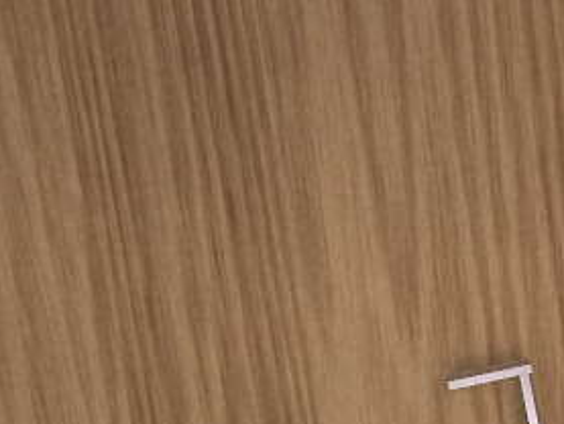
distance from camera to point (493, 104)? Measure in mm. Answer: I'd estimate 167 mm.
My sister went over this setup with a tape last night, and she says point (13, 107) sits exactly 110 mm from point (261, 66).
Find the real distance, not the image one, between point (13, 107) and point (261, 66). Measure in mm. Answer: The stated value is 110 mm.
